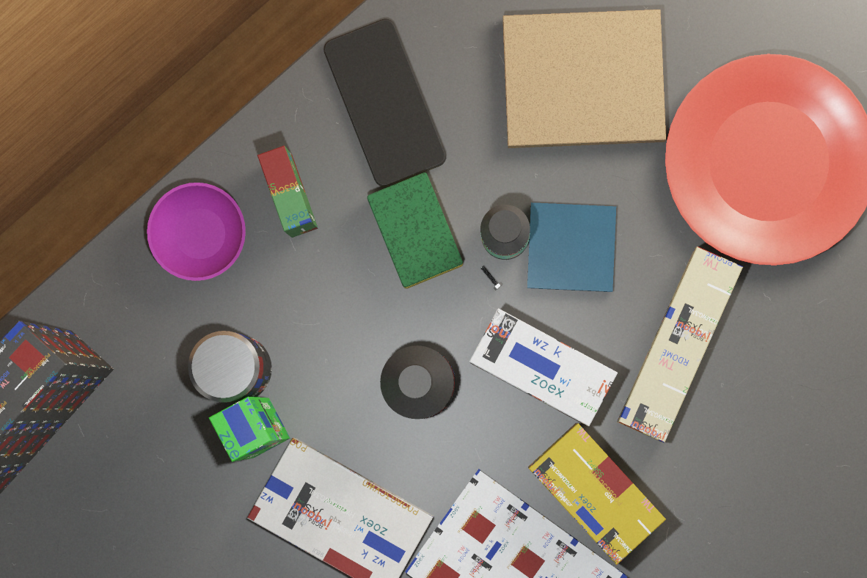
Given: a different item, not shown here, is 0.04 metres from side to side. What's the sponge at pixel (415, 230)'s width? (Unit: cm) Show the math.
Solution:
Distance from the camera ≈ 225.9 cm
Endpoints: (385, 242), (444, 218)
Span in the image = sqrt((444 - 385)^2 + (242 - 218)^2) = 64 px
Focal length ≈ 2350 px
Actual span = distance from the camera * span in the image / focal length = 225.9 * 64 / 2350 = 6.2 cm
